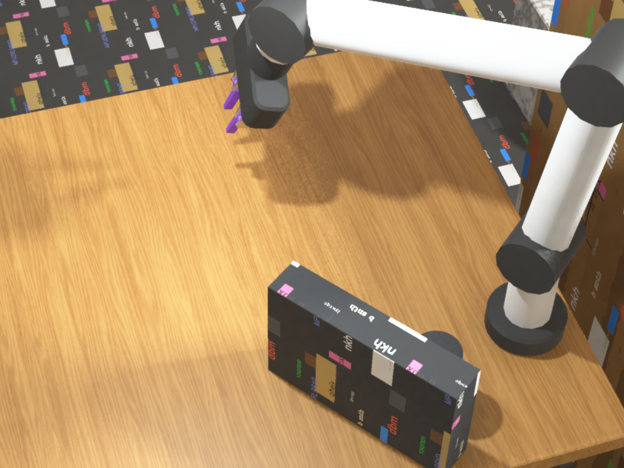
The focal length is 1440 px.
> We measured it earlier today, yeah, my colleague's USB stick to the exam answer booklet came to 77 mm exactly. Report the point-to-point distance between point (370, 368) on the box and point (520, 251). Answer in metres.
0.24
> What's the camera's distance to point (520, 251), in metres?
1.81
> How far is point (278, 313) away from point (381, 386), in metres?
0.16
